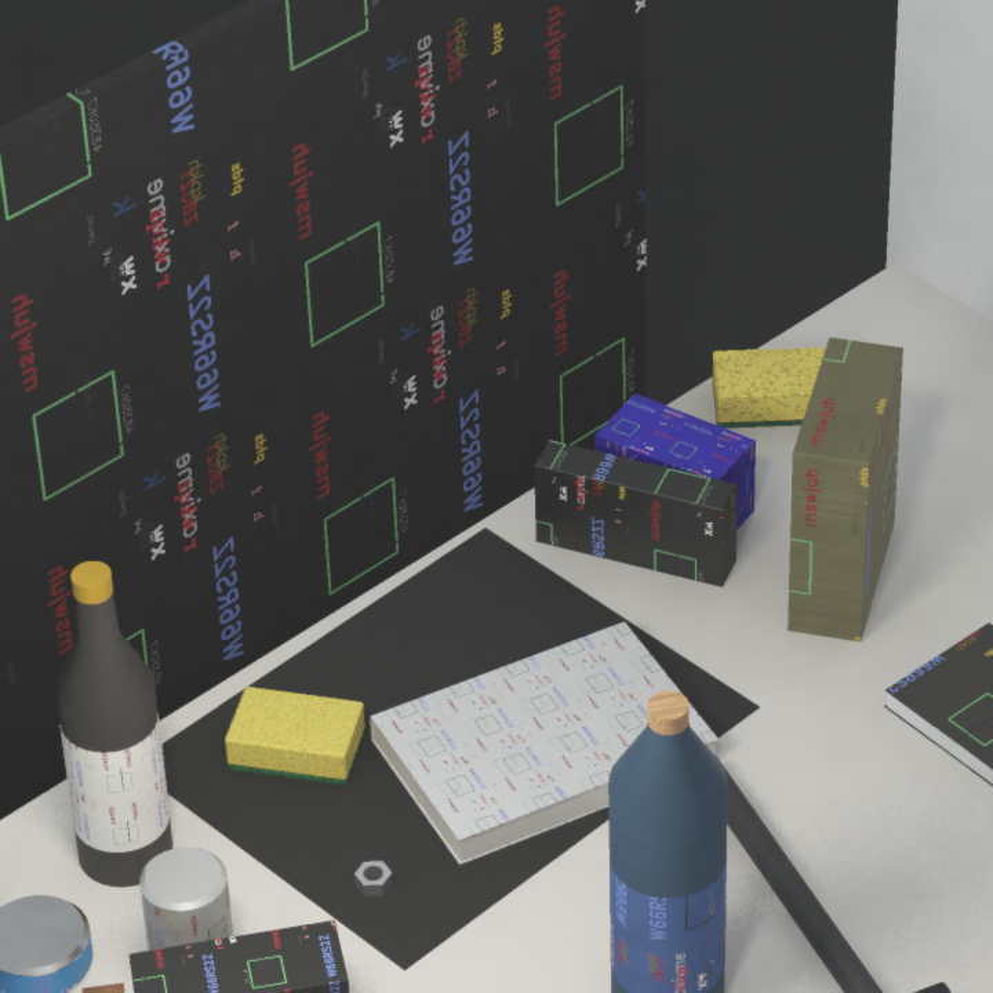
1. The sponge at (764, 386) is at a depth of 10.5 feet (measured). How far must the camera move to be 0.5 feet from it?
10 feet
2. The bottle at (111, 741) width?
Roughly 0.2 feet
